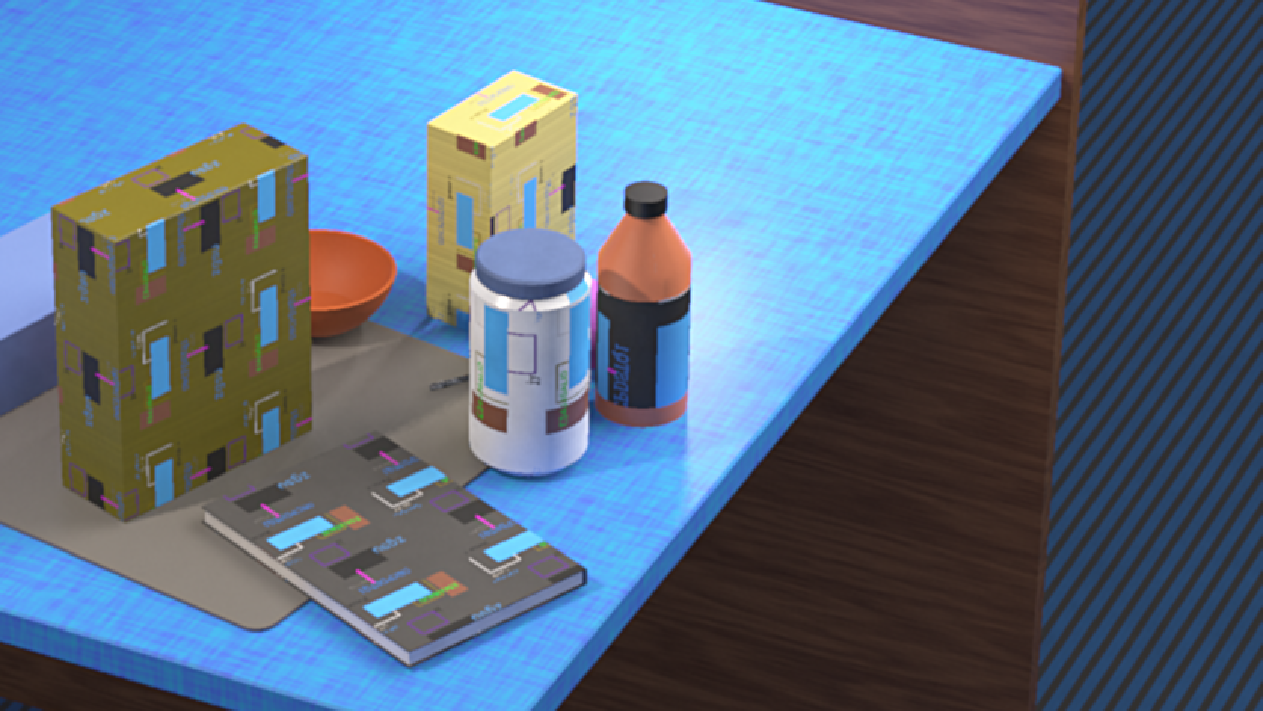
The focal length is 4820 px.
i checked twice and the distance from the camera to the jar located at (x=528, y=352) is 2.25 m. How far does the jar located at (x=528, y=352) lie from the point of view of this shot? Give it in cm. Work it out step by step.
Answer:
Depth = 225.0 cm (your figure)
There's nothing to calculate: the depth is 225.0 cm.
